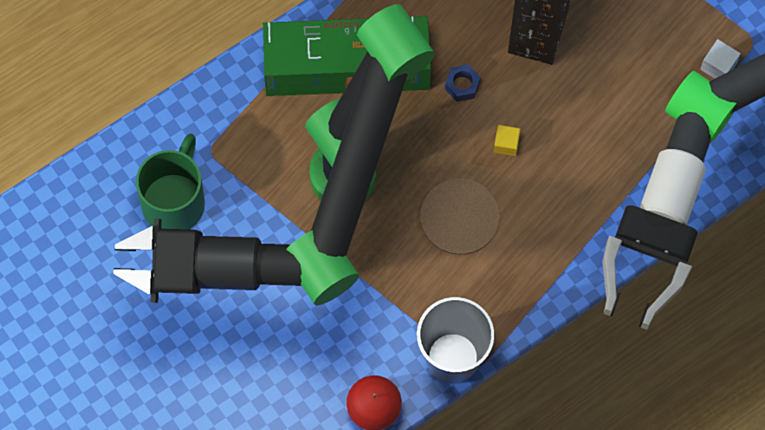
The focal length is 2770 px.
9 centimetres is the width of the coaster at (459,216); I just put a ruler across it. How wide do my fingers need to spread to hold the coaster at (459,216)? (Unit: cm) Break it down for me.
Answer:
Real size ≈ 9.0 cm (given)
No estimate is needed, so the answer is 9.0 cm.
